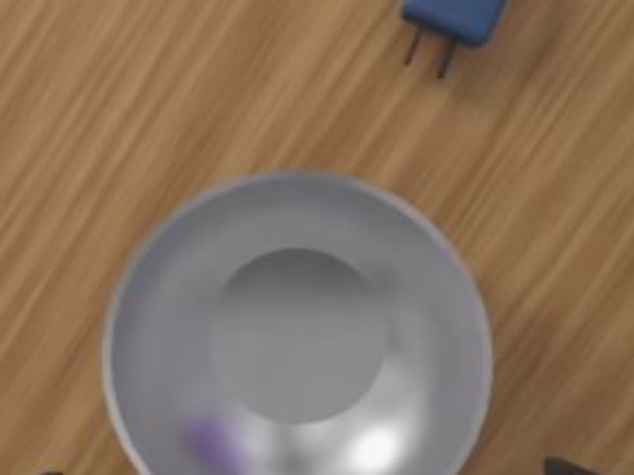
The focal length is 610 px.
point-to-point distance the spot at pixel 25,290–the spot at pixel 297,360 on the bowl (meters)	0.11
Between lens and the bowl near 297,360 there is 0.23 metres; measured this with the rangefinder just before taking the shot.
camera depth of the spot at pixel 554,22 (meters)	0.22
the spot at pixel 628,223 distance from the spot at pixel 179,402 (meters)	0.18
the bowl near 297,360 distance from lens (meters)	0.23
